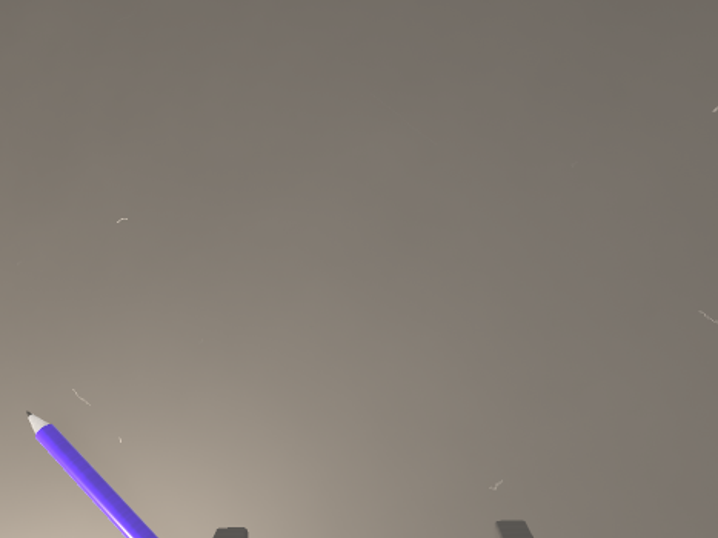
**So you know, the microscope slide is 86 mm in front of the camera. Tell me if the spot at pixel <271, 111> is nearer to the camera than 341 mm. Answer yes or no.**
Yes

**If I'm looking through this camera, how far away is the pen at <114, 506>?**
223 mm

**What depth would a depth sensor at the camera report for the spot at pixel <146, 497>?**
230 mm

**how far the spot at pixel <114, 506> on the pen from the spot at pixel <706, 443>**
260 mm

